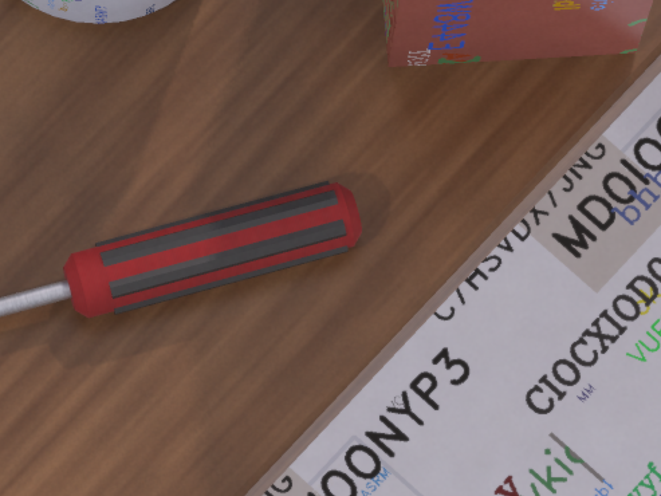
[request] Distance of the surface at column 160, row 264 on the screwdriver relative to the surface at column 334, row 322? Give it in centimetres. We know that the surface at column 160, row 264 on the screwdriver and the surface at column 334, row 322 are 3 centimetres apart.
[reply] 3 centimetres
